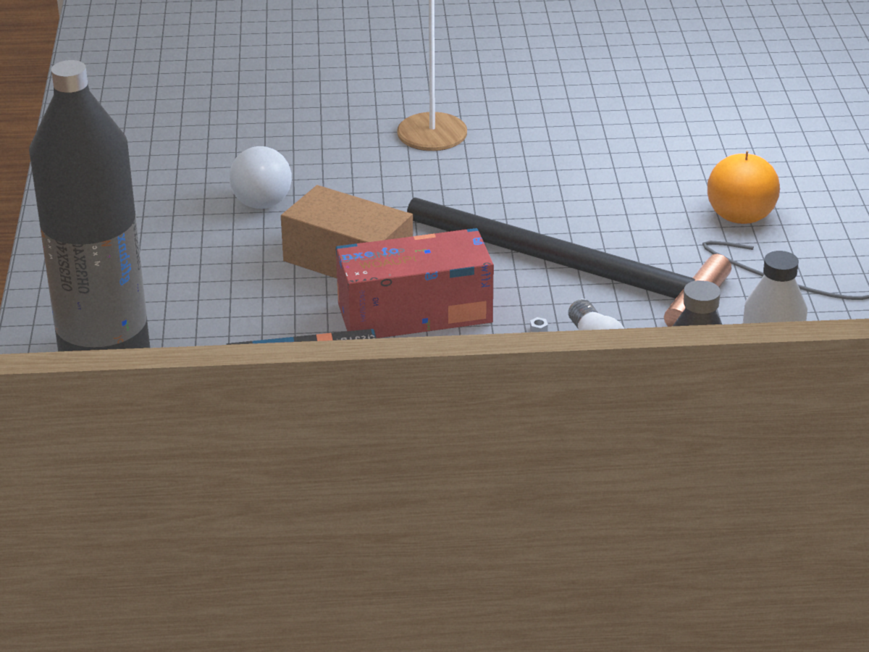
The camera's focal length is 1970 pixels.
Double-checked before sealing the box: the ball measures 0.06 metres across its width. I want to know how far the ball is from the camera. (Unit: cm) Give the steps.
True size = 6.0 cm (as stated)
Edge pixels: (232, 191), (287, 163)
Size in pixels = sqrt((287 - 232)**2 + (191 - 163)**2) = 62 px
Distance from the camera = focal length * true size / size in pixels = 1970 * 6.0 / 62 = 190.6 cm
